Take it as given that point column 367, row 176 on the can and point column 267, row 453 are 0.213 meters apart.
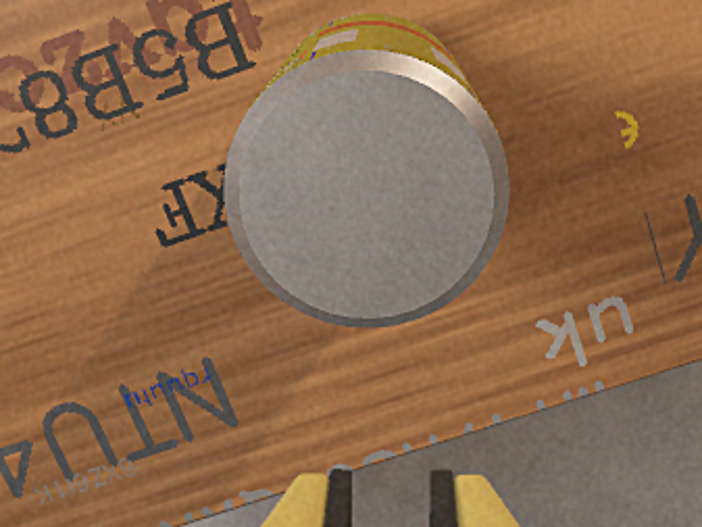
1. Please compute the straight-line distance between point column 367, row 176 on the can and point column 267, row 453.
0.213 meters
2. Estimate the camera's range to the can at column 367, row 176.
about 0.266 meters
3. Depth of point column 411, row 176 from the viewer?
about 0.265 meters
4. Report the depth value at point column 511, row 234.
about 0.414 meters
